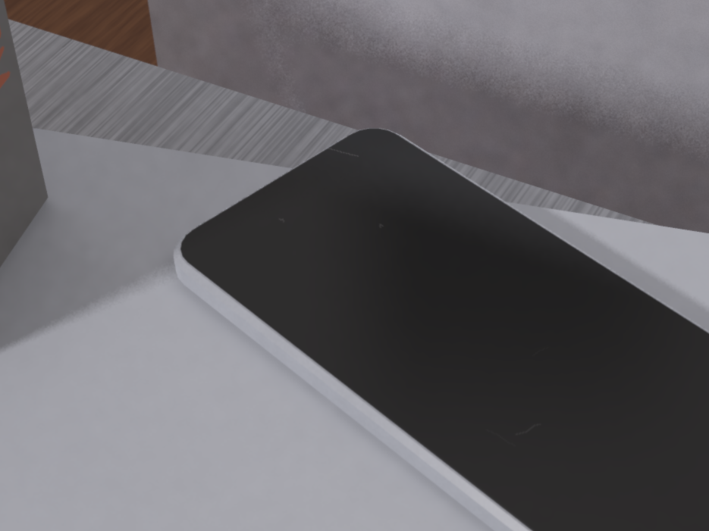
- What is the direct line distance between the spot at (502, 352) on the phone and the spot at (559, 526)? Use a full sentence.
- The Euclidean distance from the spot at (502, 352) on the phone to the spot at (559, 526) measures 52 millimeters.
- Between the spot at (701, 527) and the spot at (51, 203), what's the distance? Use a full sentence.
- As the crow flies, the spot at (701, 527) to the spot at (51, 203) is 198 millimeters.
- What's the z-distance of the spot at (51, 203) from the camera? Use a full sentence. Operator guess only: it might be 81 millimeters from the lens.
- Seen from the camera, the spot at (51, 203) lies at a depth of 438 millimeters.
